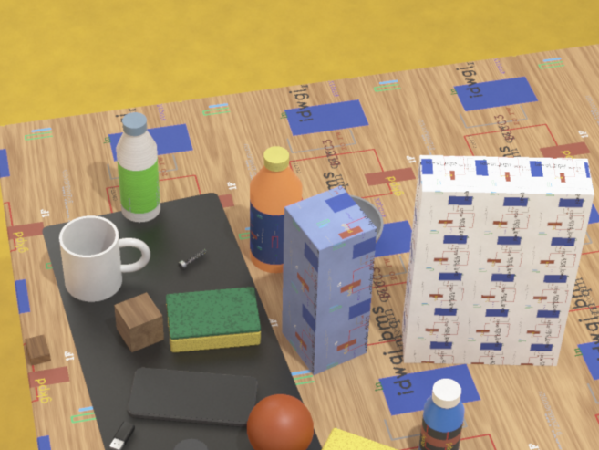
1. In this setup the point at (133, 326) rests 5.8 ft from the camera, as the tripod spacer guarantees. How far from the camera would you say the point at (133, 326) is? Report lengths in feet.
5.8 ft from the camera.
